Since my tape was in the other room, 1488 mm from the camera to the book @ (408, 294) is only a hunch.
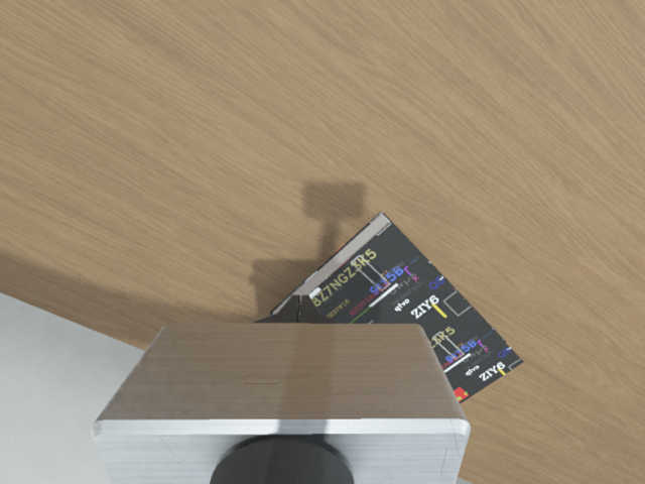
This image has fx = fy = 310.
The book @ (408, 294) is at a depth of 294 mm.
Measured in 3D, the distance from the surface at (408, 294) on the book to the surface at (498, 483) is 422 mm.
